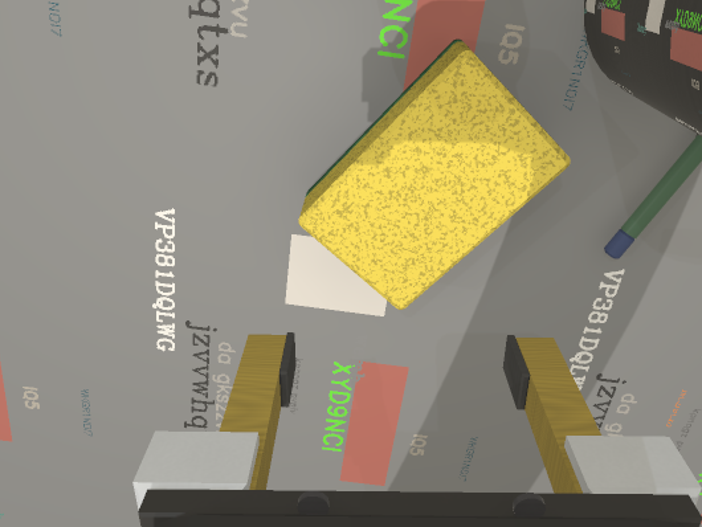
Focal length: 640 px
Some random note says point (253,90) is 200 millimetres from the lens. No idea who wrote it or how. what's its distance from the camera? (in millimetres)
257 millimetres.
